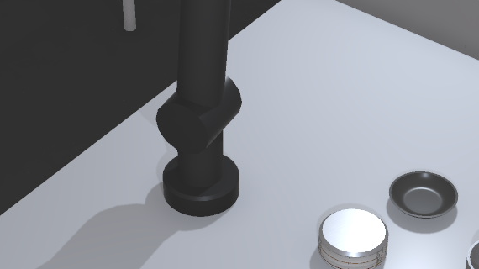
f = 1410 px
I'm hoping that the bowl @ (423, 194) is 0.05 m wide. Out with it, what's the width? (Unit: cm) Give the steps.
Distance from the camera ≈ 179.8 cm
Edge pixels: (389, 195), (457, 195)
Size in pixels = 457 - 389 = 68 px
Real size = distance from the camera · size in pixels / focal length = 179.8 · 68 / 1410 = 8.7 cm
